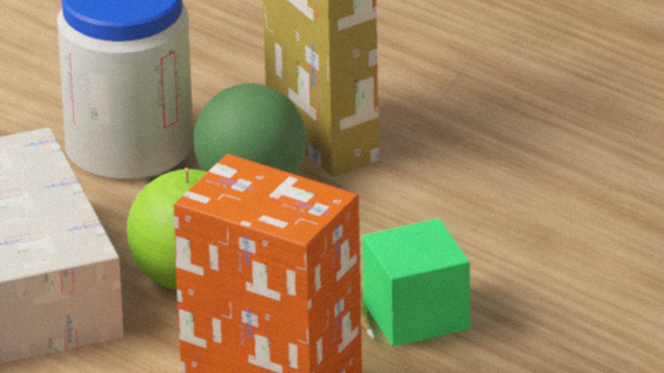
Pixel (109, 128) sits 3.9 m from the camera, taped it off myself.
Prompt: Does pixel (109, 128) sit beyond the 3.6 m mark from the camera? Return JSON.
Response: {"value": true}

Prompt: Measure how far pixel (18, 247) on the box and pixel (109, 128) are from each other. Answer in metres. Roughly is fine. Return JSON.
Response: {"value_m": 0.2}

